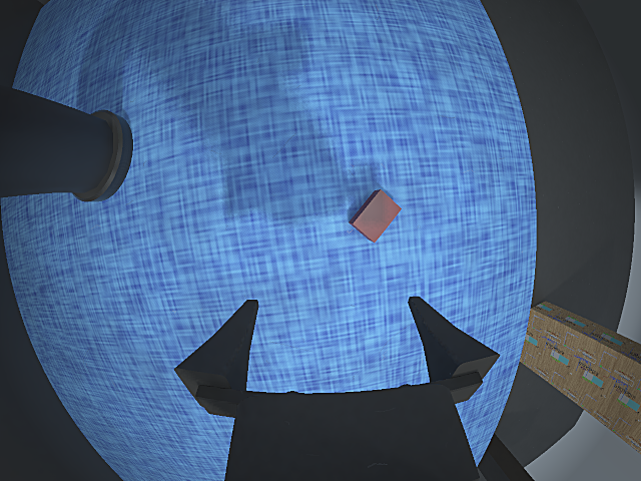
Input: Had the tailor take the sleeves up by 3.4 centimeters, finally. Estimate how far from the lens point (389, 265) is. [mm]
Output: The range from the camera to point (389, 265) is 212 mm.
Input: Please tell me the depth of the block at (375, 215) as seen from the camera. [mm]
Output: The z-distance from the camera to the block at (375, 215) is 188 mm.
